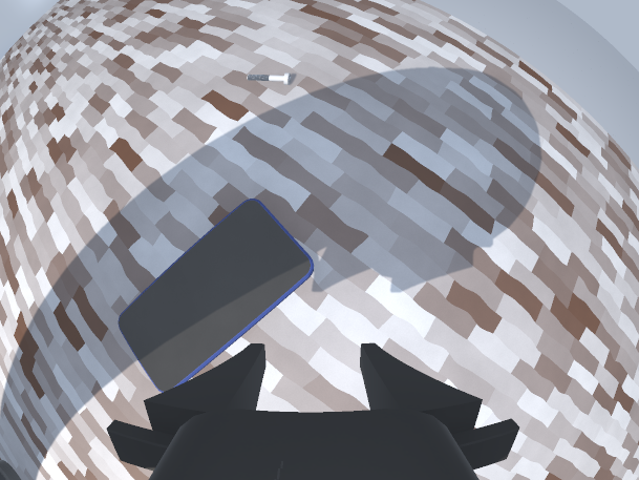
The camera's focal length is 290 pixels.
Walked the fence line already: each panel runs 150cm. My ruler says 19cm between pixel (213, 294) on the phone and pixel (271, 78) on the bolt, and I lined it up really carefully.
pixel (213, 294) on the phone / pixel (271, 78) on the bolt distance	19cm.
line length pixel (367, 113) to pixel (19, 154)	45.5cm.
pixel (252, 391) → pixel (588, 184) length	34.5cm.
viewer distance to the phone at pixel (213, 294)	18.6cm.
